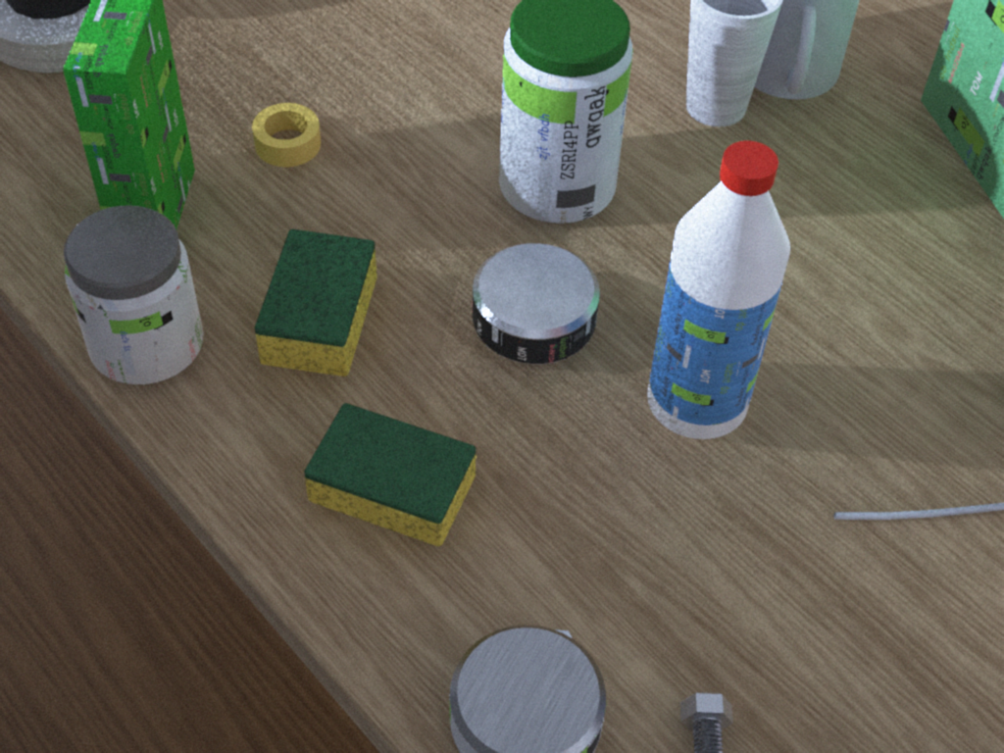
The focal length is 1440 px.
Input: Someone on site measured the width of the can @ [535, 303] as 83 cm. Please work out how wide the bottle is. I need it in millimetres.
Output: 65 millimetres
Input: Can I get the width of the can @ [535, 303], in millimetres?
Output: I think there's been a mix-up: it looks like 83 millimetres, not 83 cm.
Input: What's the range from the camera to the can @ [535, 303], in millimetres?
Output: 952 millimetres
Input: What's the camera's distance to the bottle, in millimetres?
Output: 825 millimetres
